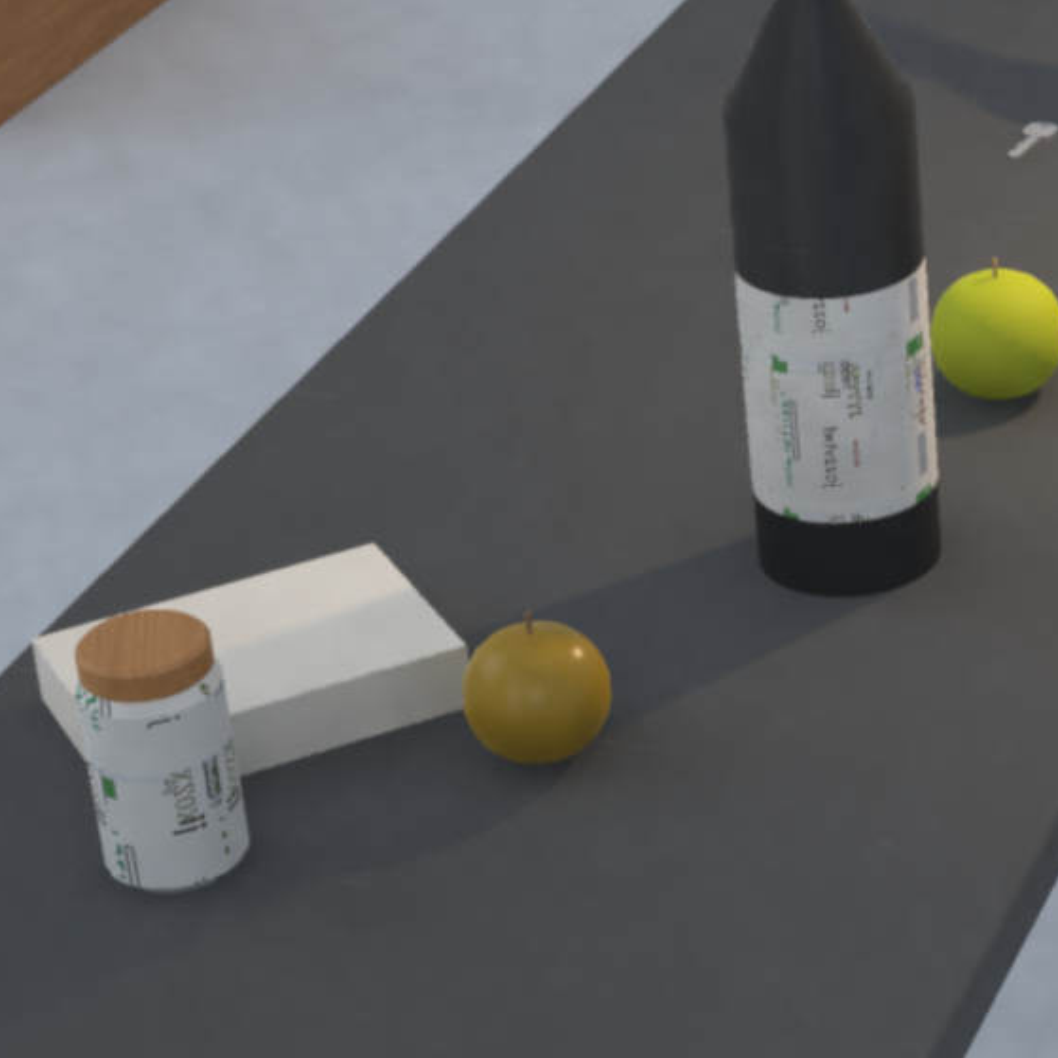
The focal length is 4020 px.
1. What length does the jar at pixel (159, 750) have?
I'd put the jar at pixel (159, 750) at 0.12 meters.
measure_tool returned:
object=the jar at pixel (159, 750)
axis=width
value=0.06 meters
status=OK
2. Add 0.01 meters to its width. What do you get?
It works out to 0.07 meters.
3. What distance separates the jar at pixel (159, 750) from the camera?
Depth: 1.69 meters.
